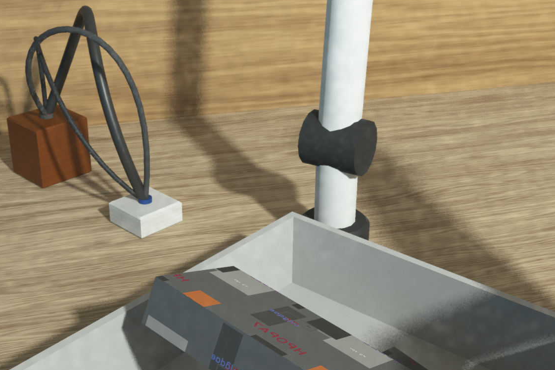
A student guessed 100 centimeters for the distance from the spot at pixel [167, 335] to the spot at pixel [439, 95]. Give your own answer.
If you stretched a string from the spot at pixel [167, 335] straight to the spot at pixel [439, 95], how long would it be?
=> around 83.6 centimeters
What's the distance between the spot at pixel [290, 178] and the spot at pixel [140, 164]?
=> around 19.3 centimeters
